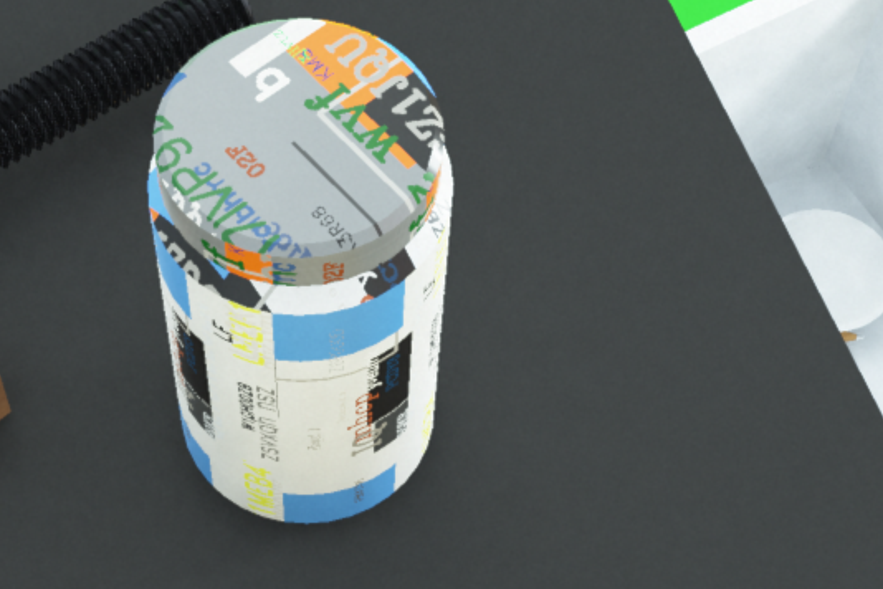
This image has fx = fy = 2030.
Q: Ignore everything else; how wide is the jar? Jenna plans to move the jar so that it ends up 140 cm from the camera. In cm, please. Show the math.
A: Depth ≈ 43.6 cm
Endpoints: (158, 258), (443, 282)
Size in pixels = √((443 - 158)² + (282 - 258)²) = 286 px
True size = depth × size in pixels / focal length = 43.6 × 286 / 2030 = 6.1 cm
